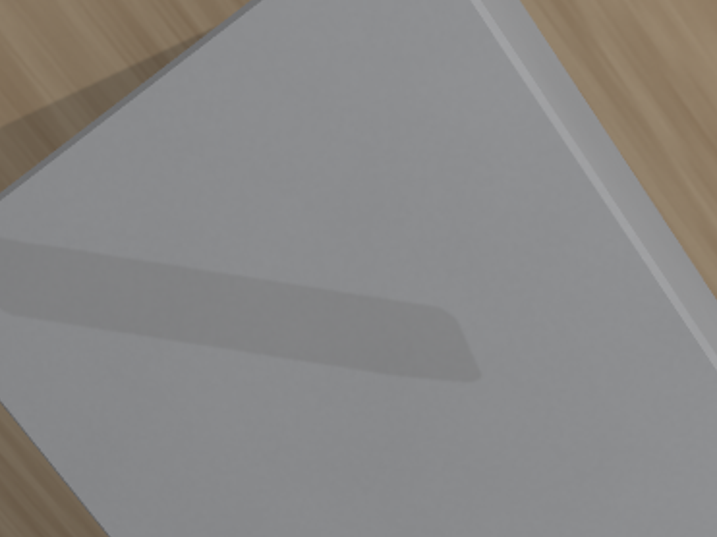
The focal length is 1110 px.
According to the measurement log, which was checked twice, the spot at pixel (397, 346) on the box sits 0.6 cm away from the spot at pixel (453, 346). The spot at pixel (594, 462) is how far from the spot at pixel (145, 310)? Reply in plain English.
A string stretched from the spot at pixel (145, 310) to the spot at pixel (594, 462) would measure 5.1 cm.
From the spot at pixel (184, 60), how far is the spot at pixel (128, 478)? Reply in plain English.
Going straight from the spot at pixel (184, 60) to the spot at pixel (128, 478) covers 4.8 cm.
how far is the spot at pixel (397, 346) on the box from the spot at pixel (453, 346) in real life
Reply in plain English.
The straight-line distance between the spot at pixel (397, 346) on the box and the spot at pixel (453, 346) is 0.6 cm.
